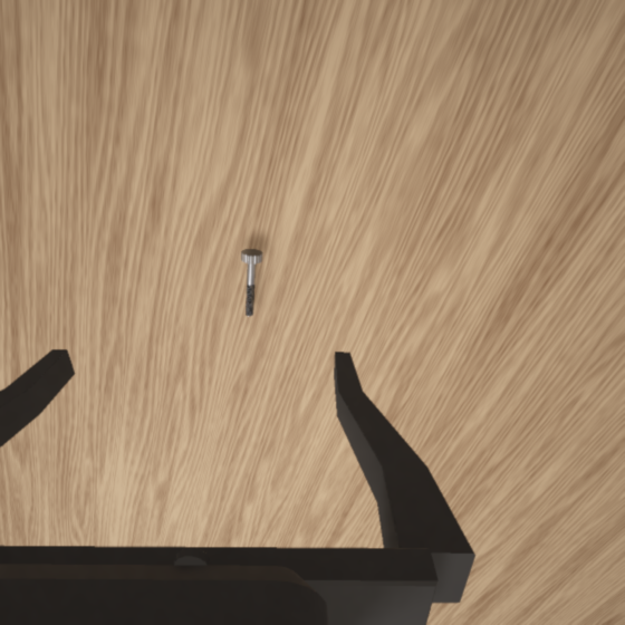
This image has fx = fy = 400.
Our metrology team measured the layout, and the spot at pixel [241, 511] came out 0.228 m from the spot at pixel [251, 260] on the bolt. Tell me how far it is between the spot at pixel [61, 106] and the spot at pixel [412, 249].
0.192 m
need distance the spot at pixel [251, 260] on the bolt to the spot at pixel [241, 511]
0.228 m
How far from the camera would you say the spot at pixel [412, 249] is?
0.22 m
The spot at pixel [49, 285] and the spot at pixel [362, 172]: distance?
0.198 m
